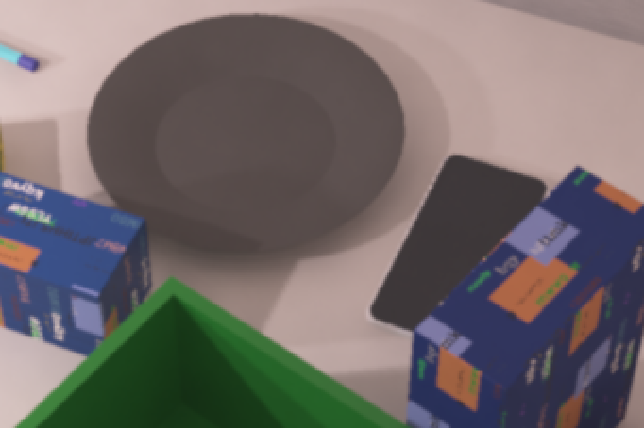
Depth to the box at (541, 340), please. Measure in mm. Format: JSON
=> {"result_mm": 1111}
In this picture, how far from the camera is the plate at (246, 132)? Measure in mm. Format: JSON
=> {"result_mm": 1477}
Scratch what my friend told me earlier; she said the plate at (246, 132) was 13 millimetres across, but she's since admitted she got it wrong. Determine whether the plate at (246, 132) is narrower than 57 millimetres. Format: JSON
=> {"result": false}
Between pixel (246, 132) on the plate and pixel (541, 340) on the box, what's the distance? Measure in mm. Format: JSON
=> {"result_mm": 418}
